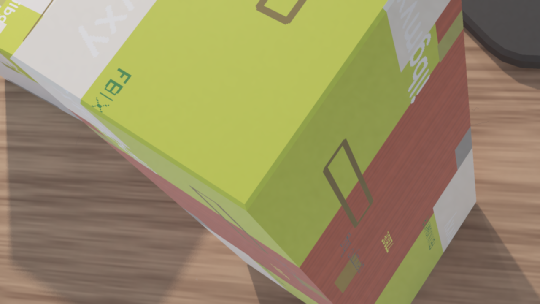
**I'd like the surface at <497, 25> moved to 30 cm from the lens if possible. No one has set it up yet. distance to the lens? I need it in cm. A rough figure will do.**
34 cm

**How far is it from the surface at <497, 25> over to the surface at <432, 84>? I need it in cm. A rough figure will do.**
15 cm

